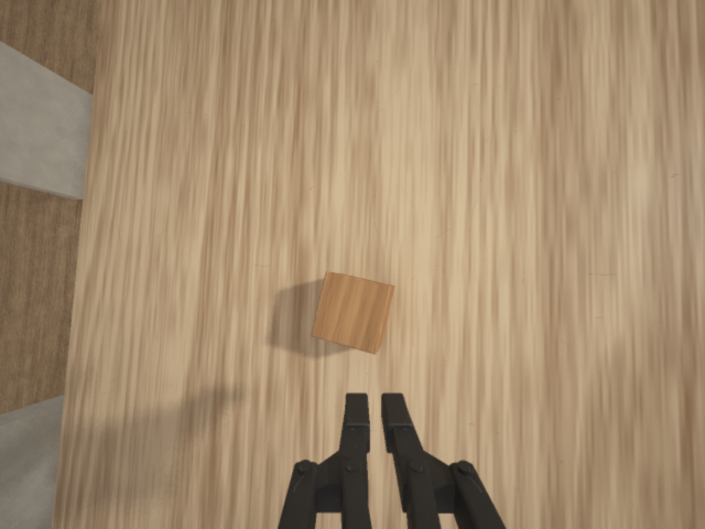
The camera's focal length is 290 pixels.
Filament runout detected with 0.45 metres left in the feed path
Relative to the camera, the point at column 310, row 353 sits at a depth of 0.27 metres.
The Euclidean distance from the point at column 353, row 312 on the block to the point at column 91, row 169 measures 0.36 metres.
